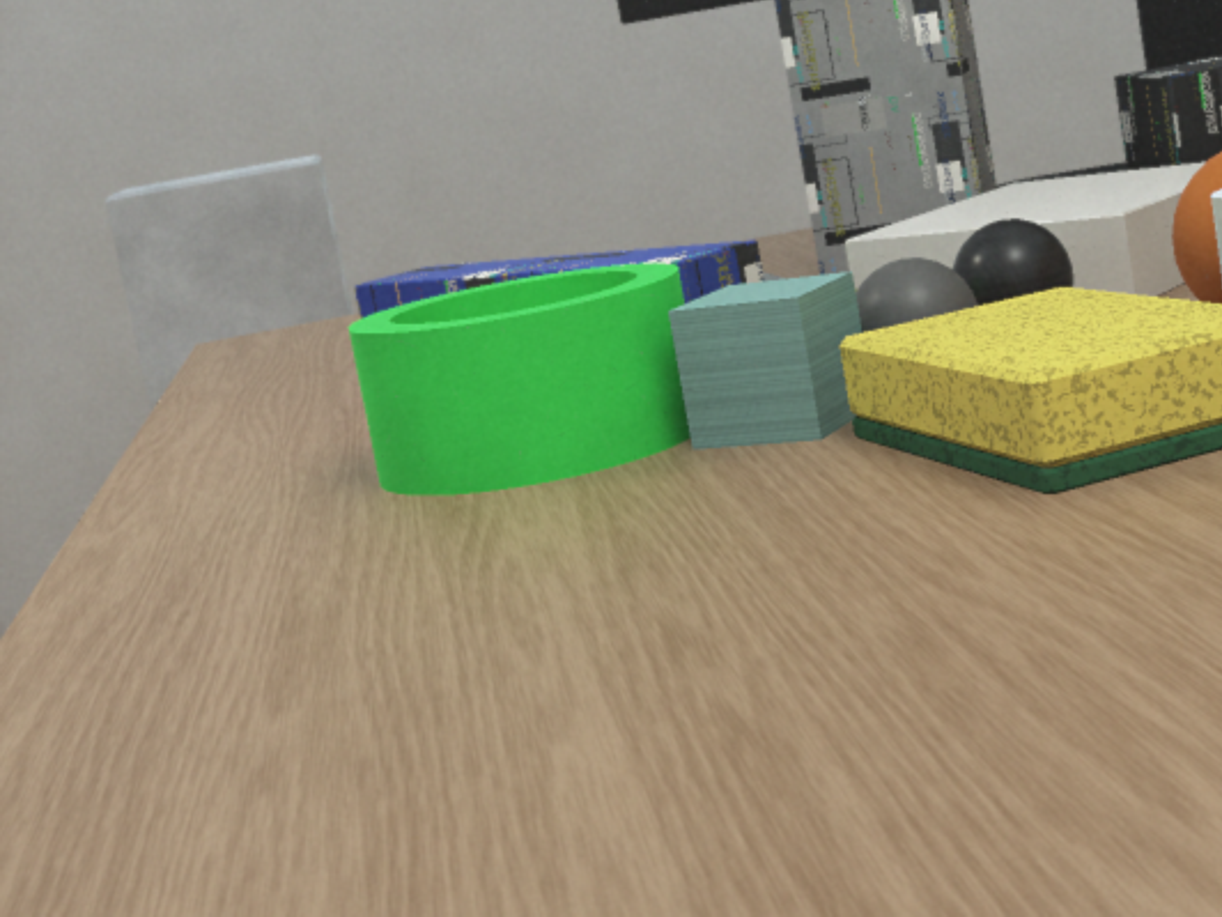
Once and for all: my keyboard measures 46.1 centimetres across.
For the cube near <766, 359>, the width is 4.6 centimetres.
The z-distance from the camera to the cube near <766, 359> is 59.7 centimetres.
